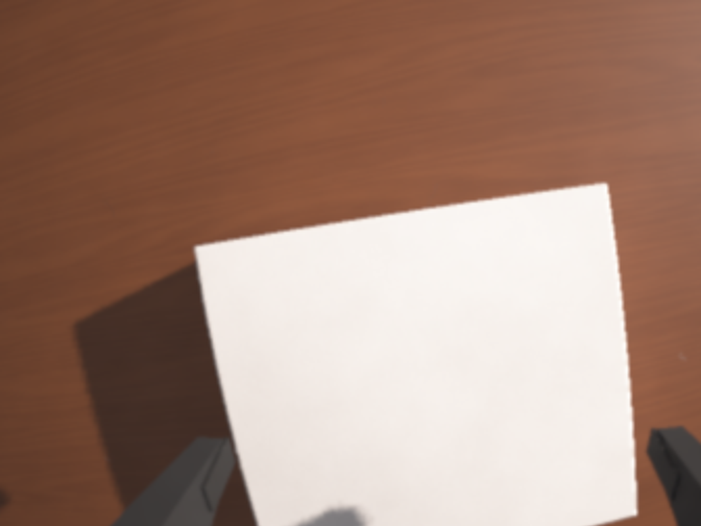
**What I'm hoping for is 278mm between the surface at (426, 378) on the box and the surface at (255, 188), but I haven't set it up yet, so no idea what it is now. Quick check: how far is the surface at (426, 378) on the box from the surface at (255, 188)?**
91mm

